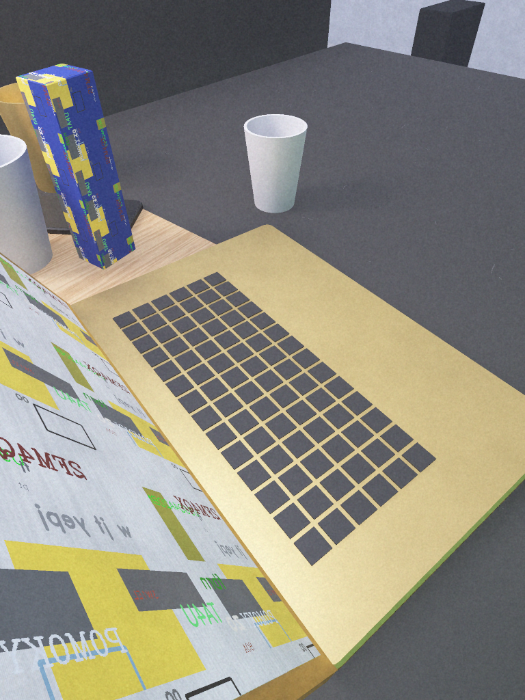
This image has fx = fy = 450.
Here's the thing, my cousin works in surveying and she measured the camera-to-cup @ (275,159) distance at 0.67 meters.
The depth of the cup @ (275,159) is 0.67 meters.
